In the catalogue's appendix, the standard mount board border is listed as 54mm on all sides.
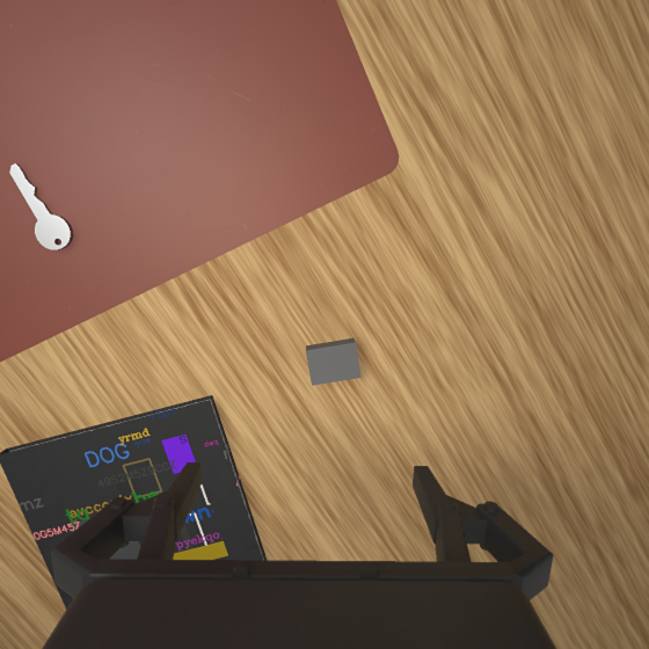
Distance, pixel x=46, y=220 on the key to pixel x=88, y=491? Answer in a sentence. The 3D distance between pixel x=46, y=220 on the key and pixel x=88, y=491 comes to 171mm.
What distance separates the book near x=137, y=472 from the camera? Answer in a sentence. Measured from the camera, the book near x=137, y=472 is 282mm away.
